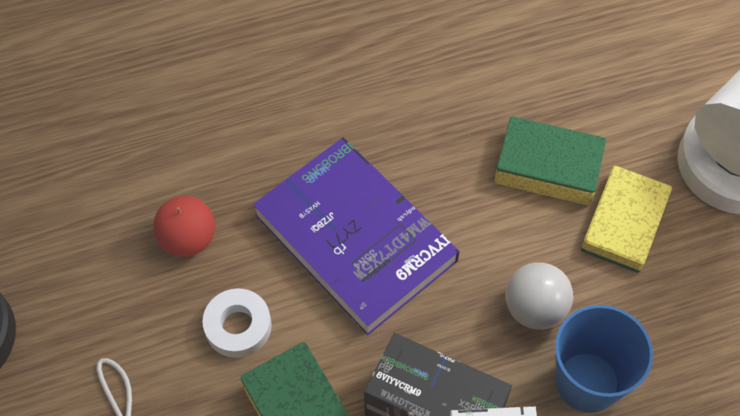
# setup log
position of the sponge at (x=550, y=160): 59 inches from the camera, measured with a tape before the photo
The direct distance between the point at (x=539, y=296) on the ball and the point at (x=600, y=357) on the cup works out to 5 inches.
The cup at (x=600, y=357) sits 55 inches from the camera.
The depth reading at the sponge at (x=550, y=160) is 59 inches.
